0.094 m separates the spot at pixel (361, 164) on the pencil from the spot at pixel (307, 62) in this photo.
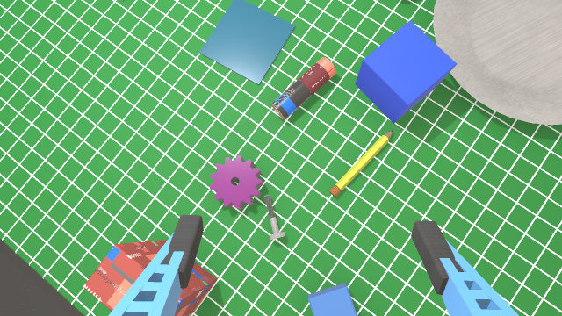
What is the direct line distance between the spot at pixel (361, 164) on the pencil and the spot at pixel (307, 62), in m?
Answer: 0.094 m
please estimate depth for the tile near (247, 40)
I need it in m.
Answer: 0.301 m
